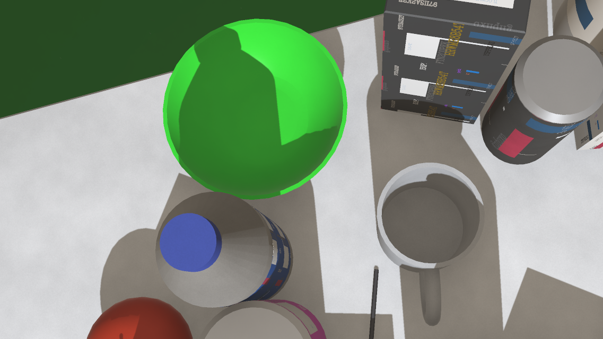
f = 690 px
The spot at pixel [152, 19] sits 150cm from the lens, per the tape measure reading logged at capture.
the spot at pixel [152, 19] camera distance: 150cm
